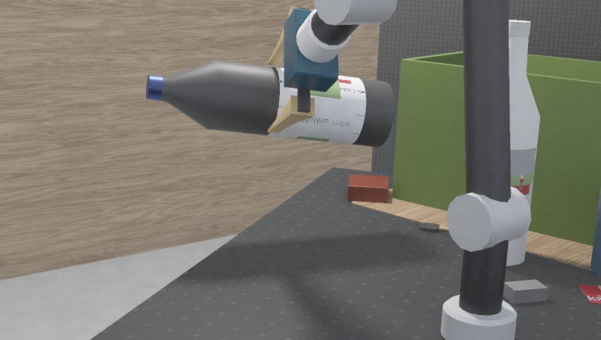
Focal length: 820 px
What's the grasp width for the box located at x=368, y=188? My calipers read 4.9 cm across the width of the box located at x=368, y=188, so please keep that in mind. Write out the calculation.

True size ≈ 4.9 cm (given)
No estimate is needed, so the answer is 4.9 cm.
